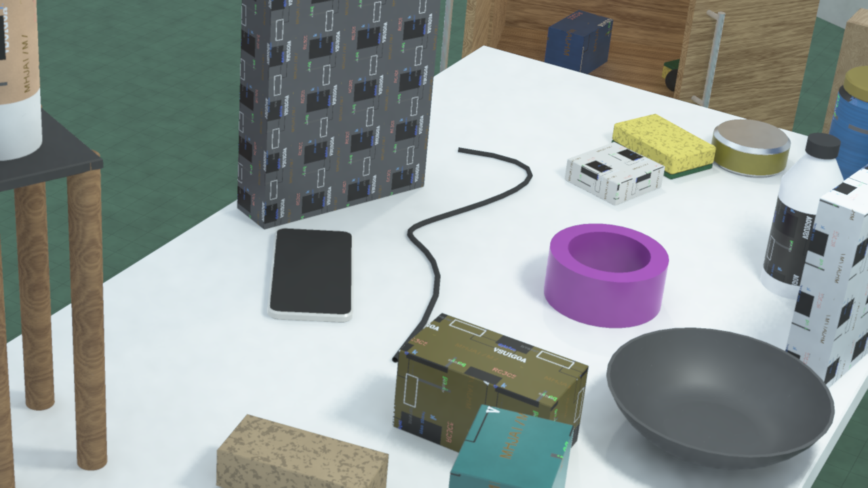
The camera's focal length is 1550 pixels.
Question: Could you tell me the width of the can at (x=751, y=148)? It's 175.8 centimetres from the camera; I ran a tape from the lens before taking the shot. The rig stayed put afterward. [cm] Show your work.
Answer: Depth = 175.8 cm (given)
Edges: (711, 141), (788, 155)
Span in pixels = √((788 − 711)² + (155 − 141)²) = 78 px
True span = depth × span in pixels ÷ focal length = 175.8 × 78 ÷ 1550 = 8.8 cm
